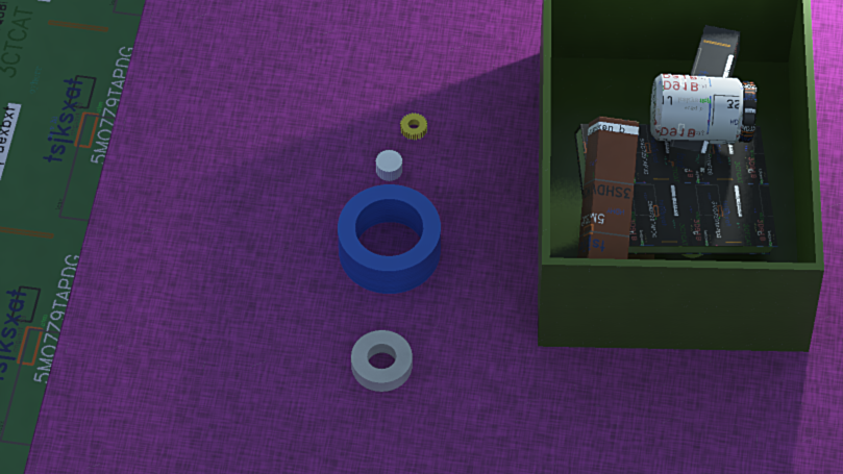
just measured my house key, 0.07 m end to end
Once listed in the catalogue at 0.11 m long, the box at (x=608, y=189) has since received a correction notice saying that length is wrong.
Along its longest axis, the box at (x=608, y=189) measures 0.15 m.
